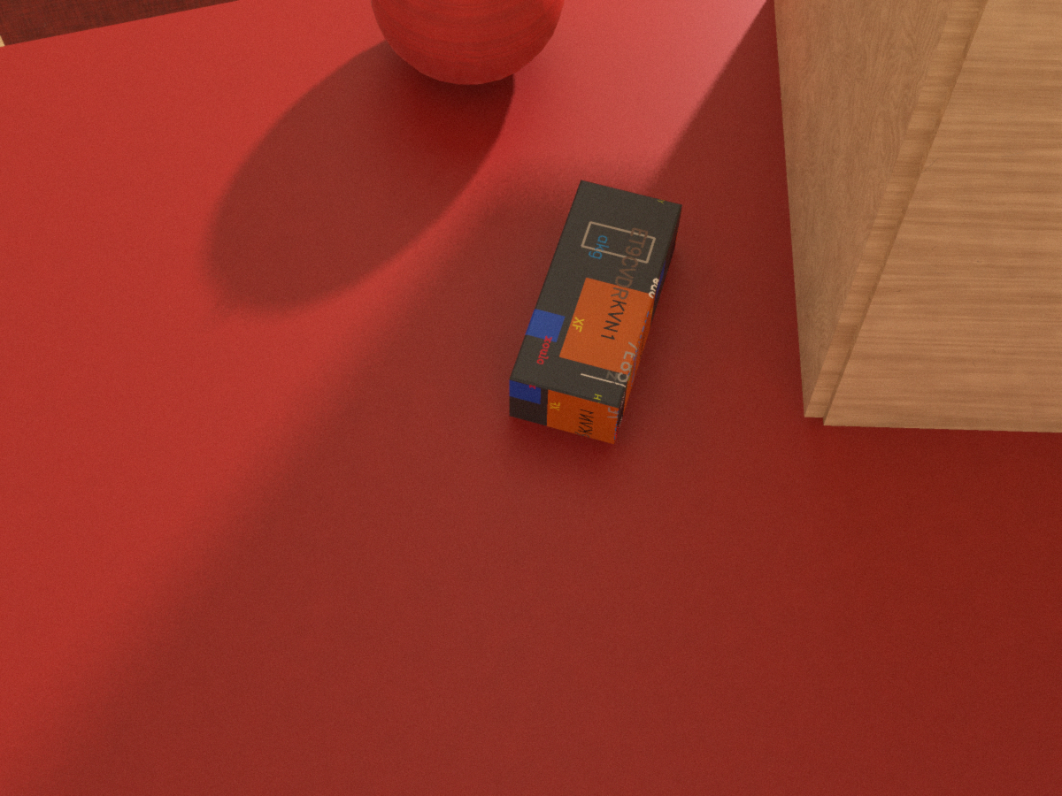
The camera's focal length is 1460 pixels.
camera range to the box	0.554 m
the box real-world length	0.101 m
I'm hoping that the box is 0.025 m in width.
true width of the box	0.044 m
